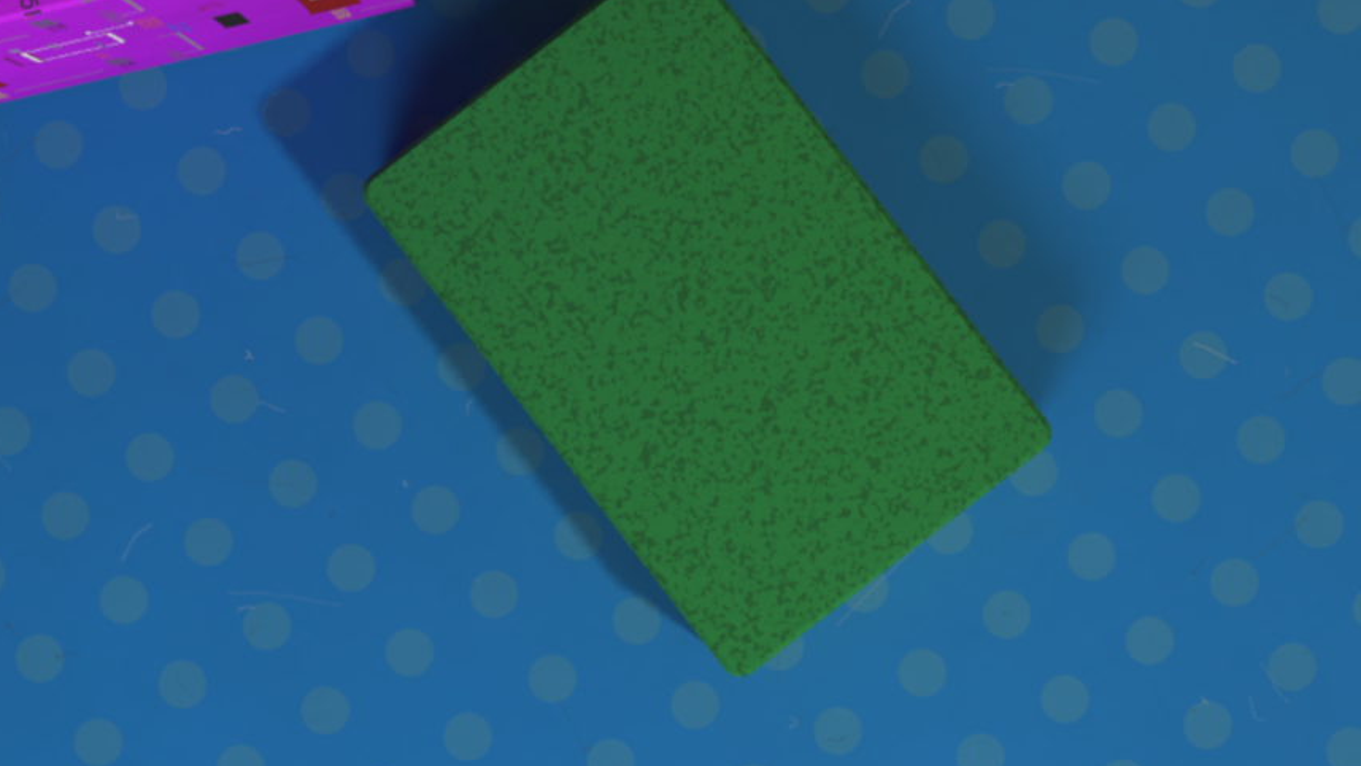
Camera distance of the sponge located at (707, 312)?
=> It's about 45.3 cm away.
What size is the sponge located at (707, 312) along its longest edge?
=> My estimate is 10.4 cm.
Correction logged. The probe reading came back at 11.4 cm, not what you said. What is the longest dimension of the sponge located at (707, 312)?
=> It's 11.4 cm, as stated.
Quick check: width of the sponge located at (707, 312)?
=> 7.4 cm
